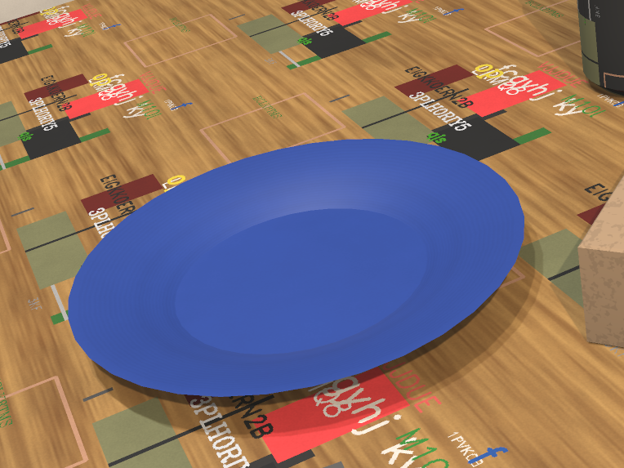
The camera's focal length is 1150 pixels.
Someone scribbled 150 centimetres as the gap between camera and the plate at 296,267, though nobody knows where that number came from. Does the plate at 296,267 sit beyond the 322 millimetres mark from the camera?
Yes.

